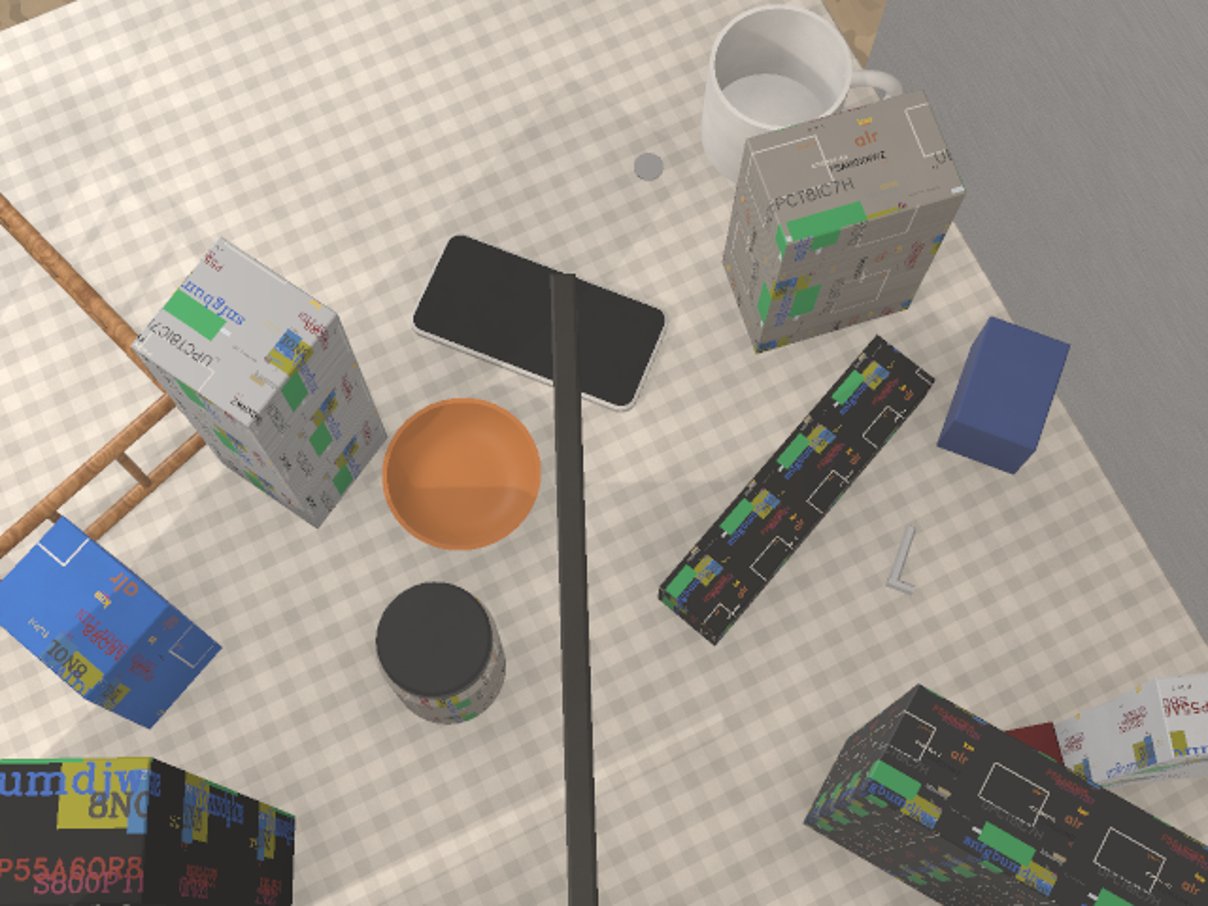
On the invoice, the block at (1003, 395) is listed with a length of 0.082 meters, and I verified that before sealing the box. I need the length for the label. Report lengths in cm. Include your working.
Actual size = 8.2 cm (as stated)
So the length is 8.2 cm.
